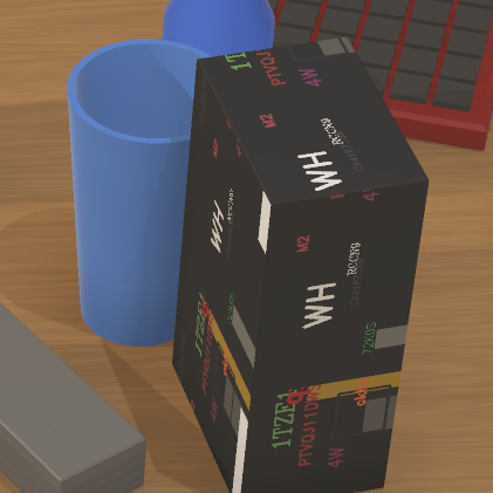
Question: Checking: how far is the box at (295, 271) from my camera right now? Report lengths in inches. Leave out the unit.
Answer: 45.2

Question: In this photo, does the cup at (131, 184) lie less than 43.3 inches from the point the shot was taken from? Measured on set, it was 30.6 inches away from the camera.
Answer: Yes

